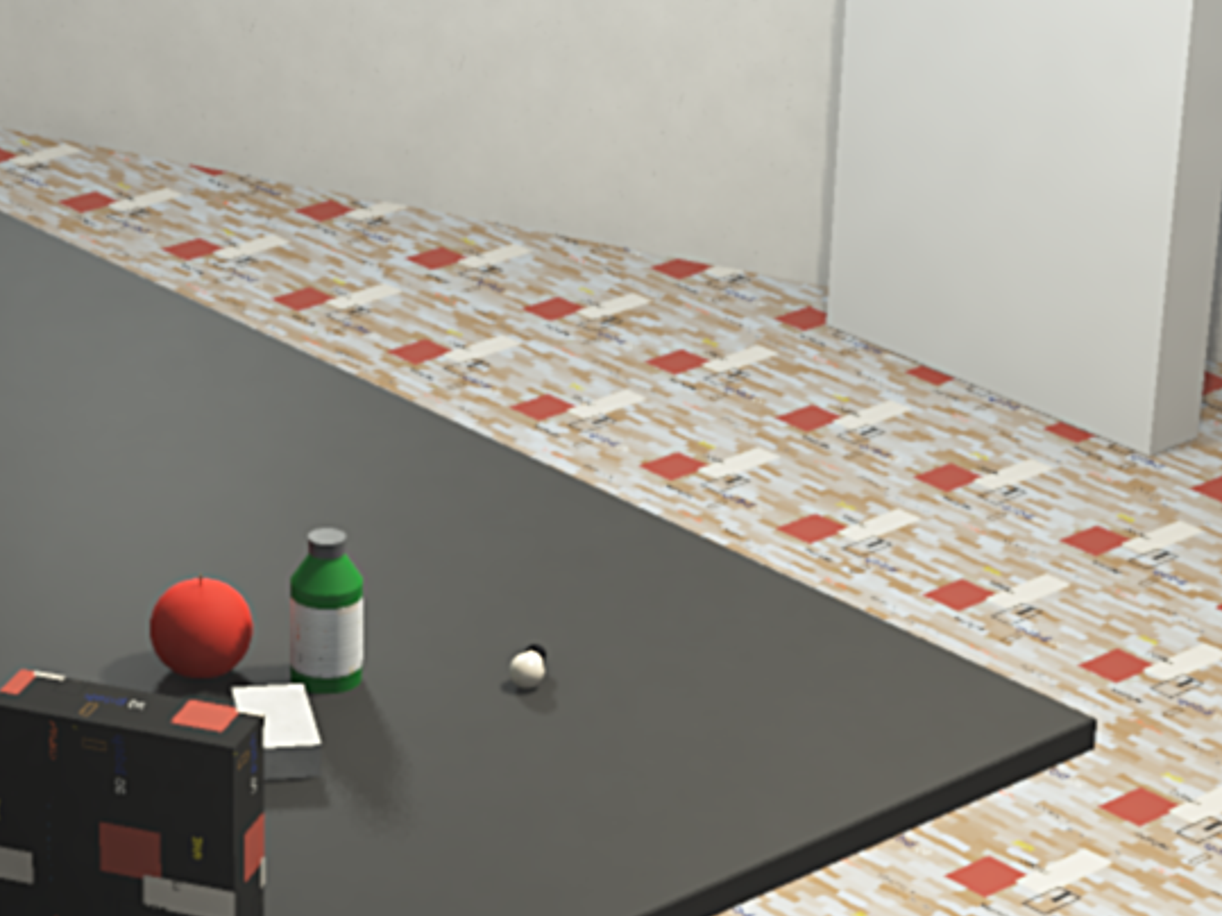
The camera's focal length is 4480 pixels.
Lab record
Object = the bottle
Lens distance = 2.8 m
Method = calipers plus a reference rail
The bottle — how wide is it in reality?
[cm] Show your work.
Distance ≈ 280.0 cm (your figure)
Edges: (291, 611), (361, 611)
Size in the image = 361 − 291 = 70 px
Actual size = distance × size in the image / focal length = 280.0 × 70 / 4480 = 4.4 cm
